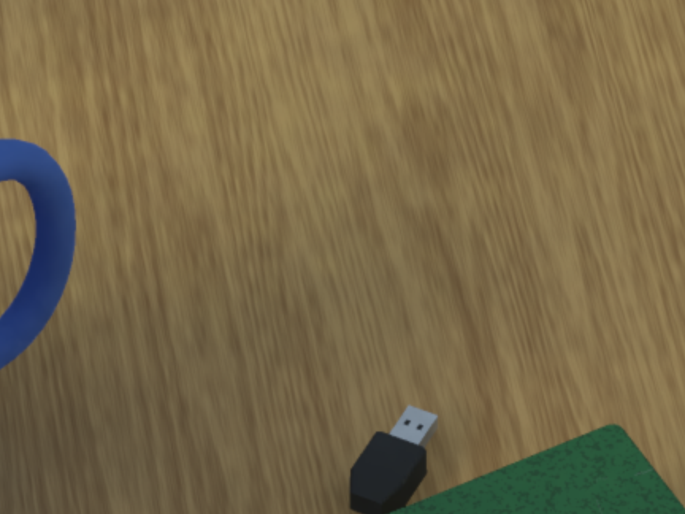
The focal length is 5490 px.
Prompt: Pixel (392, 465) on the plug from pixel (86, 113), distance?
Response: 0.16 metres.

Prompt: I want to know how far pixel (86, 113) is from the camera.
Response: 1.44 metres.

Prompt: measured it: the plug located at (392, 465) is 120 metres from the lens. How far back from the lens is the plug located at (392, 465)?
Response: It looks closer to 1.34 metres, so I'd double-check that 120 metres.

